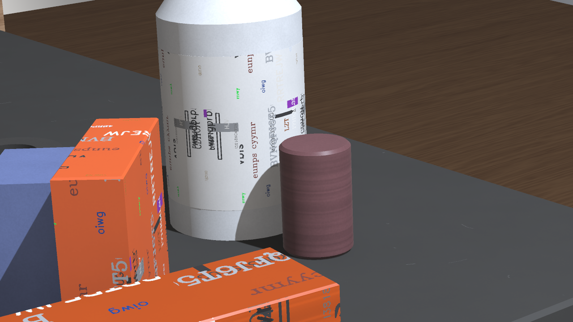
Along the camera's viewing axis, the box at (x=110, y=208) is 492 millimetres out.
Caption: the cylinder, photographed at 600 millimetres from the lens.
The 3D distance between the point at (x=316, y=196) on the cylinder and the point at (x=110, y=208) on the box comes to 133 millimetres.
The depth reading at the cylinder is 600 millimetres.
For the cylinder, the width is 32 millimetres.
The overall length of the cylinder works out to 57 millimetres.
